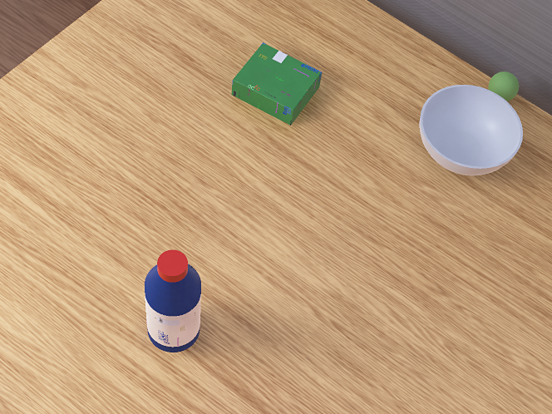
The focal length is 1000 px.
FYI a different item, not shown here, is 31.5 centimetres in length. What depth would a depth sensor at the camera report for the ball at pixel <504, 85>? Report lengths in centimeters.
Approx. 130.2 centimetres.
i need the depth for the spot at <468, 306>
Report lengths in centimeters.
Approx. 116.1 centimetres.
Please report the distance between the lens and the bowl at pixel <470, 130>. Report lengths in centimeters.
Approx. 129.7 centimetres.
